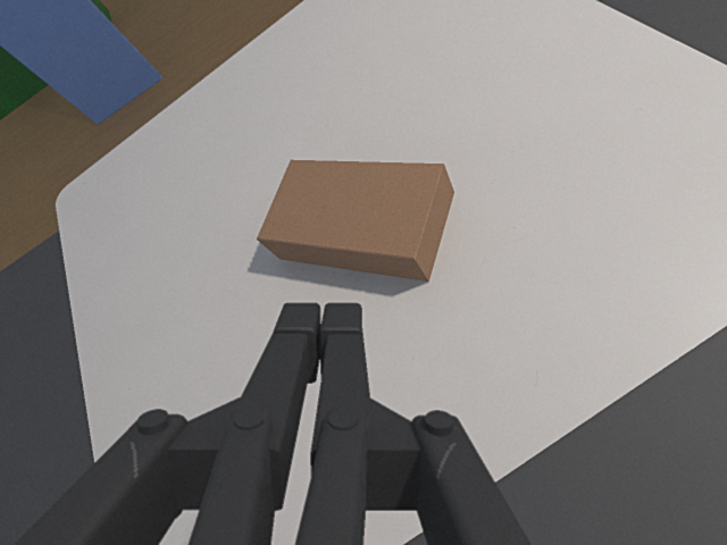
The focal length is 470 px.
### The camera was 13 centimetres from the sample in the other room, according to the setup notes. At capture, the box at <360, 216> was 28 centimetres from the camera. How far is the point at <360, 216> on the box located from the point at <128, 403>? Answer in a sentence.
I get 21.1 centimetres.

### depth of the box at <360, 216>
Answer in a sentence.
You said it's 28 centimetres.

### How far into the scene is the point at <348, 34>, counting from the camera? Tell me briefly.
41.3 centimetres from the camera.

